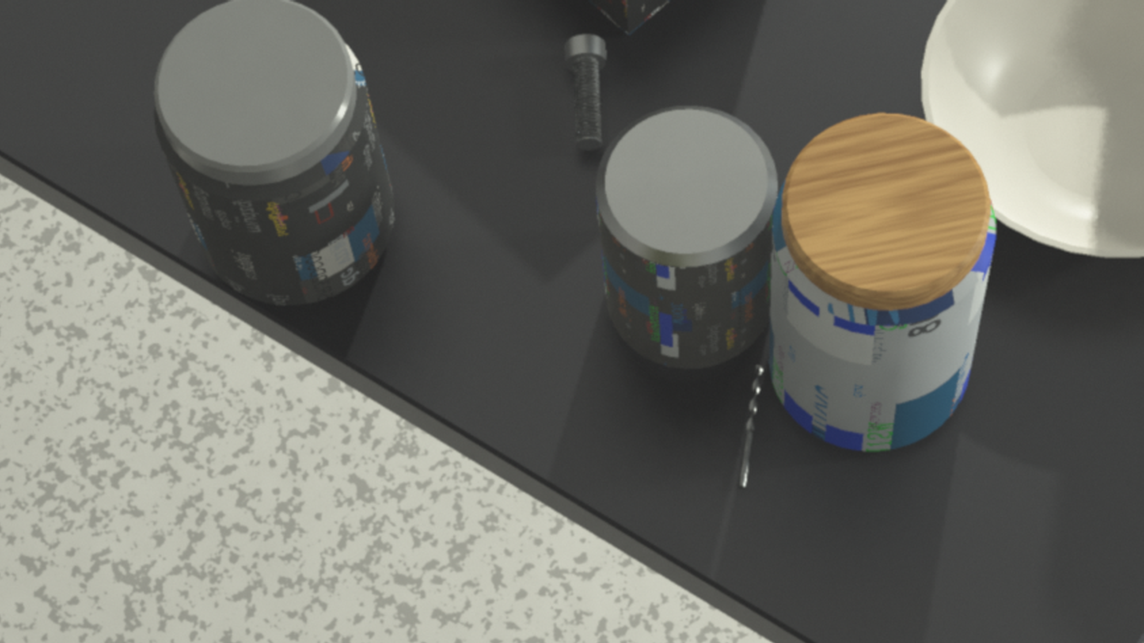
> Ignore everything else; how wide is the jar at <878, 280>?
approx. 8.4 cm
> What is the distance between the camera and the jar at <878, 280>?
approx. 105.8 cm
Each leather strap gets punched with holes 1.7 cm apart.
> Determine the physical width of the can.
approx. 6.9 cm
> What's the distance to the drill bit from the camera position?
approx. 120.2 cm
